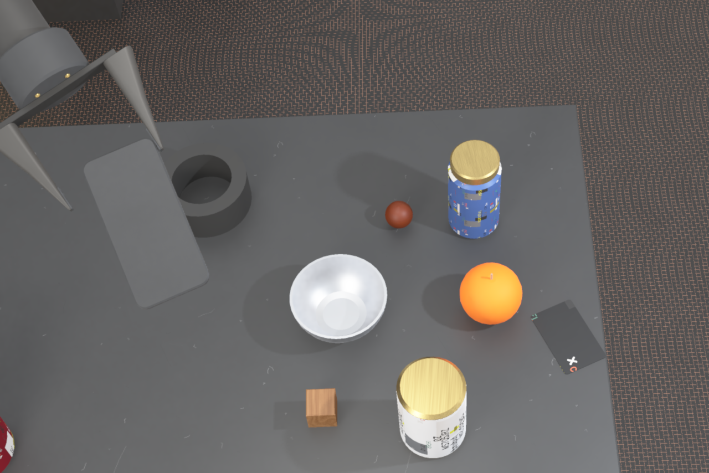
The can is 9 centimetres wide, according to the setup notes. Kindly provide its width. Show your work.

Real size ≈ 9.0 cm (your figure)
No estimate is needed, so the answer is 9.0 cm.
